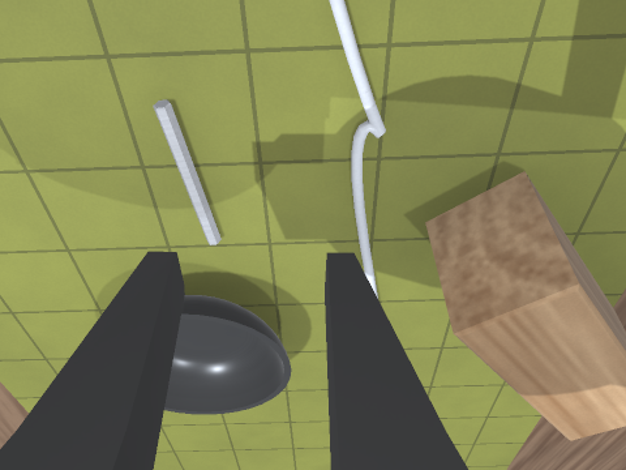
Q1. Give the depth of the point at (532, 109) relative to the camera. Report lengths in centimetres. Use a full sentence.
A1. Seen from the camera, the point at (532, 109) lies at a depth of 16.1 cm.

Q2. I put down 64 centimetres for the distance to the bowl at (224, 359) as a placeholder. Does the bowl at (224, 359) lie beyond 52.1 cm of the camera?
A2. No.

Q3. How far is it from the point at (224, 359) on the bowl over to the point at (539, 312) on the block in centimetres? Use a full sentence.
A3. Taking depth into account, the point at (224, 359) on the bowl and the point at (539, 312) on the block are 15.1 cm apart.

